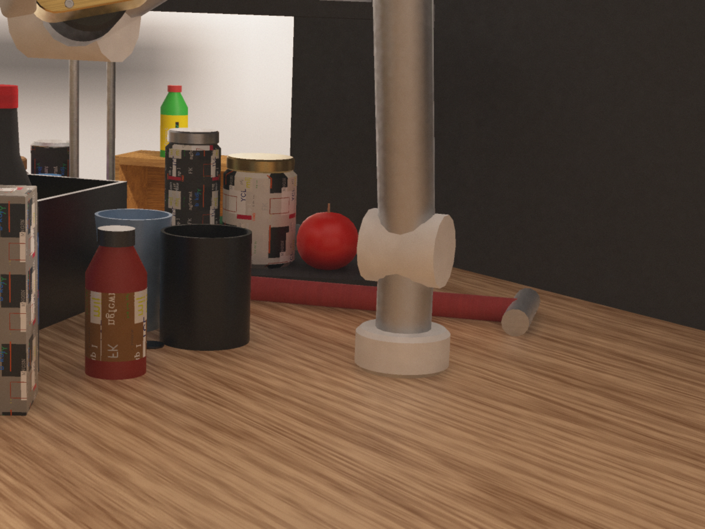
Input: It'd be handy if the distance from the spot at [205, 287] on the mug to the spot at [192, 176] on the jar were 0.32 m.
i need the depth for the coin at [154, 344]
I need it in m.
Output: 1.165 m.
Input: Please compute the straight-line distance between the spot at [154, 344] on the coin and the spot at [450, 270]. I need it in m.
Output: 0.272 m.
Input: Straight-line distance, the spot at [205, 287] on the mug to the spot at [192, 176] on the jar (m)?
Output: 0.335 m.
